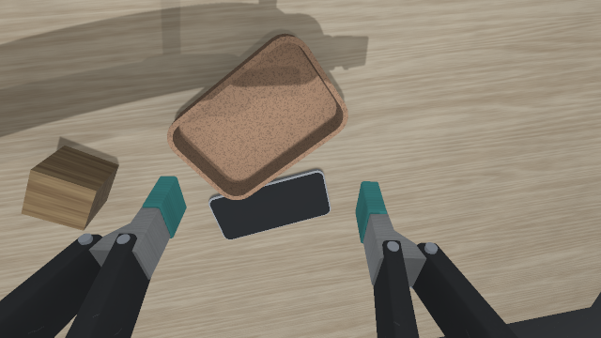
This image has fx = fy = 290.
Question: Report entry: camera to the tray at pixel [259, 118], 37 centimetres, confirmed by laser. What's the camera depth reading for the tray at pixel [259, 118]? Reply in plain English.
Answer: 37 centimetres.

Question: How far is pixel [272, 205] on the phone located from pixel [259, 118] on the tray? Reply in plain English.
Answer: 13.4 centimetres

